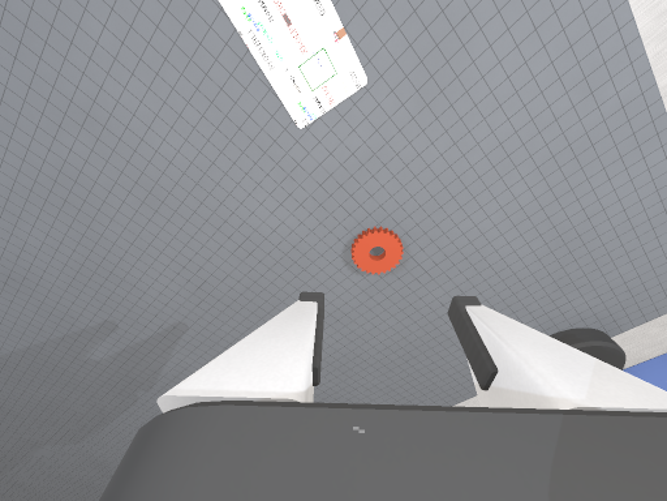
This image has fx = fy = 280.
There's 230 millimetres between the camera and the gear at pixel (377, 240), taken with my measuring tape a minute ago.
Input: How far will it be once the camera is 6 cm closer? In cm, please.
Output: 17 cm
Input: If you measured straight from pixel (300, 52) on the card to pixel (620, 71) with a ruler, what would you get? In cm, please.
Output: 19.7 cm
